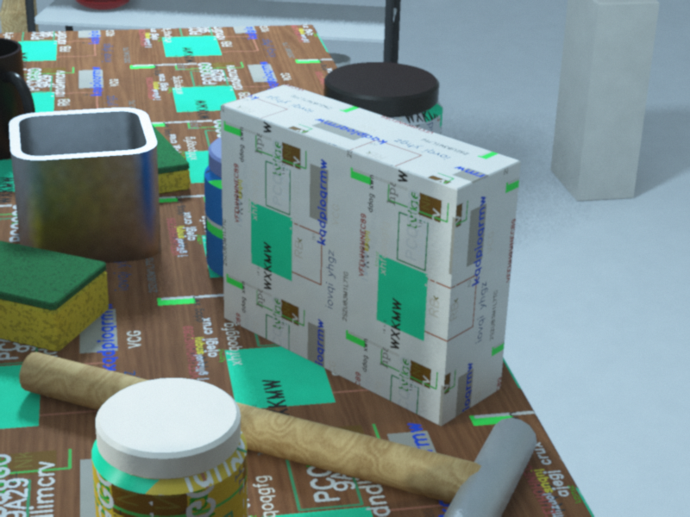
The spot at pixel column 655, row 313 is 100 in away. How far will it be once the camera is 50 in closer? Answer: 50 in
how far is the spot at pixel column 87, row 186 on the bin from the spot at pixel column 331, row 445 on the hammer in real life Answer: 12.2 in
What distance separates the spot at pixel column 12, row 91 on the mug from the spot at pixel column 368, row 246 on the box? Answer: 18.5 in
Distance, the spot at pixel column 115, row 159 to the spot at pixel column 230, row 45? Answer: 21.5 in
